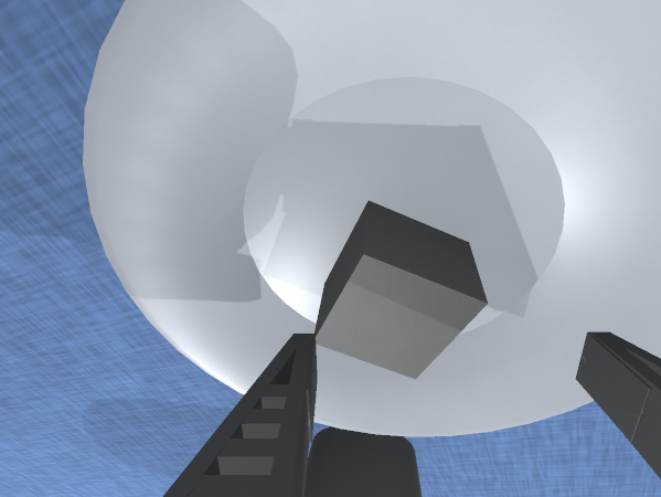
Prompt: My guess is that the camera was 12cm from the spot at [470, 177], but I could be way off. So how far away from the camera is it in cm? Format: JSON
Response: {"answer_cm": 9}

